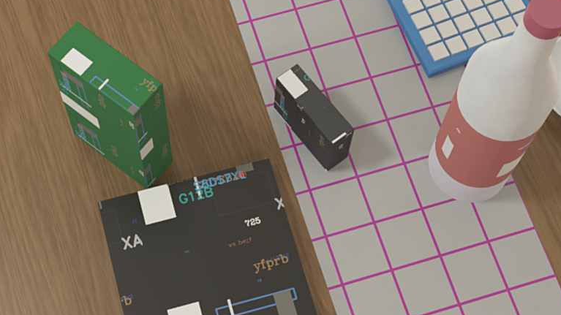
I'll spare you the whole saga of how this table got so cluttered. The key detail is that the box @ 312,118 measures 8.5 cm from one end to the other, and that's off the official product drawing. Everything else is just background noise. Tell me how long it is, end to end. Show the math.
True span ≈ 8.5 cm (from the question)
So the length is 8.5 cm.
